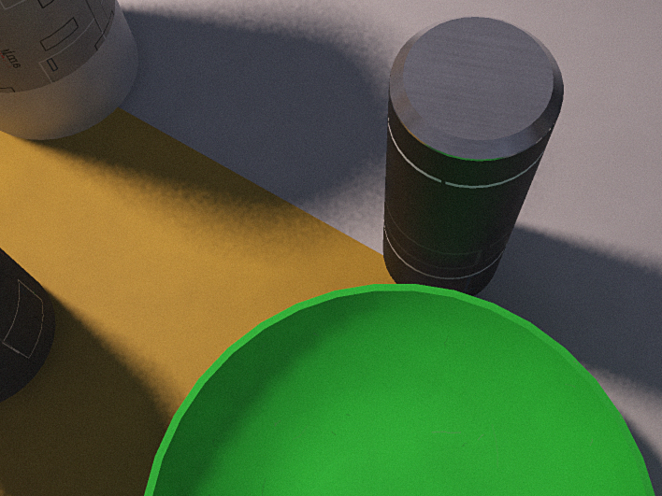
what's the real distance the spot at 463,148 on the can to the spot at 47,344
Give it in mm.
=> ~208 millimeters.
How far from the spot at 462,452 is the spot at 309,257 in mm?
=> ~111 millimeters.
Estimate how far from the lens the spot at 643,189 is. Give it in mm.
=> ~360 millimeters.
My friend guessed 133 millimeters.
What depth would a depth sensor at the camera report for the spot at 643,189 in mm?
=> ~360 millimeters.
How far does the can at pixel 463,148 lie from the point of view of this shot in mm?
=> ~220 millimeters.
